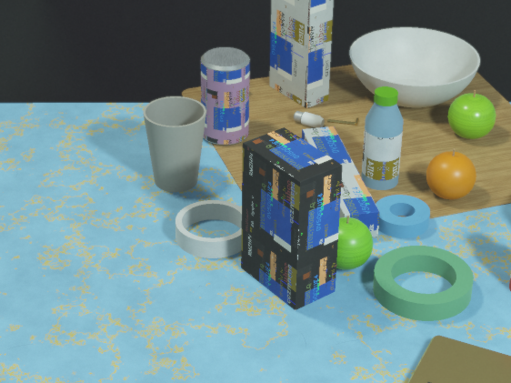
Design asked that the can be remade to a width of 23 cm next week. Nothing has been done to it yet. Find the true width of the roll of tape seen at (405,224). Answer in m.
0.06 meters.
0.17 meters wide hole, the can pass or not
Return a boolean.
True
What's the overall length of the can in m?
0.13 meters.
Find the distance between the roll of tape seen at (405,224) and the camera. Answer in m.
1.61 meters.
